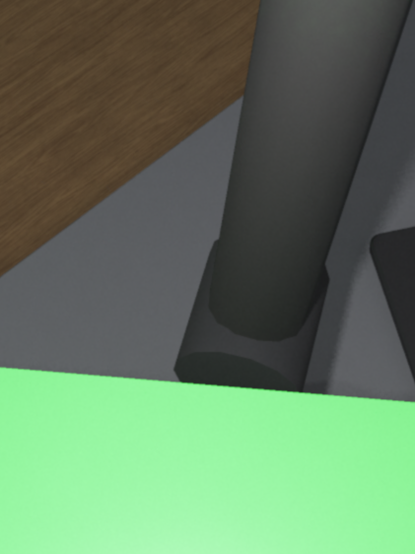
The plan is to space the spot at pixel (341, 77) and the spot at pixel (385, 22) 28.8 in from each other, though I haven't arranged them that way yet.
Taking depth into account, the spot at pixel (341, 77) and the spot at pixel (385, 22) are 1.1 in apart.
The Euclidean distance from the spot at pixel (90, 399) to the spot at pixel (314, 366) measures 18.3 in.
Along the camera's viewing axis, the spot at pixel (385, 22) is 15 in out.
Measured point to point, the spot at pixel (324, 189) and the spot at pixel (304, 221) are 0.9 in apart.
